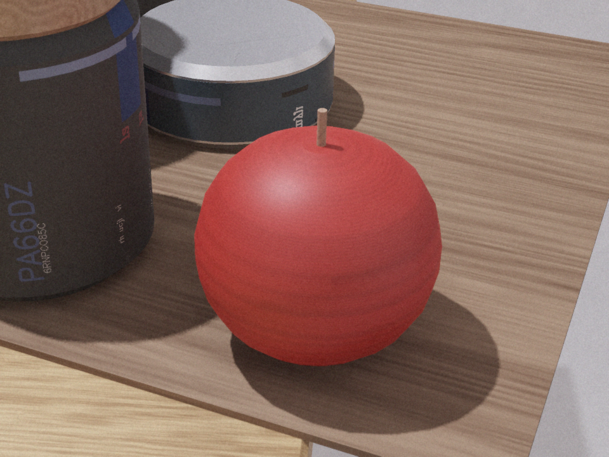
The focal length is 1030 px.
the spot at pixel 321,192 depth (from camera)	26 centimetres
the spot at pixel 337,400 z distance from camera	28 centimetres
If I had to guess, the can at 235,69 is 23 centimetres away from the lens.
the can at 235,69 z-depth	38 centimetres
